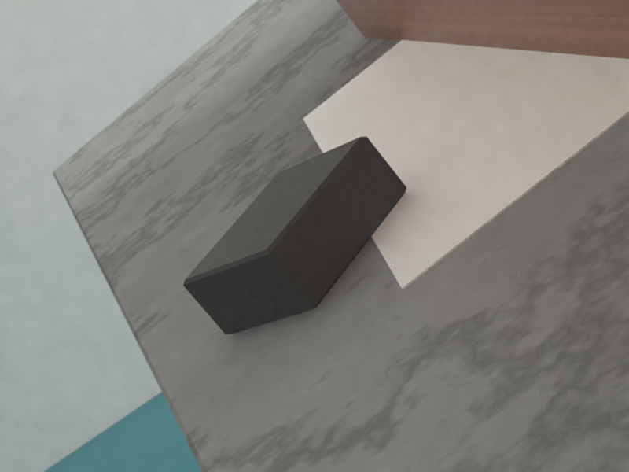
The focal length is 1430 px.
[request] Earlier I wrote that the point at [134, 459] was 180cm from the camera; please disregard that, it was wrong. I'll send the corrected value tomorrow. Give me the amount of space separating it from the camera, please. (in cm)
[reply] 348.5cm
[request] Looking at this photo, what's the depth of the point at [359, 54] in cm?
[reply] 70.7cm
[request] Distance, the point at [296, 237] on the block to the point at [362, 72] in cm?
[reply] 23.9cm
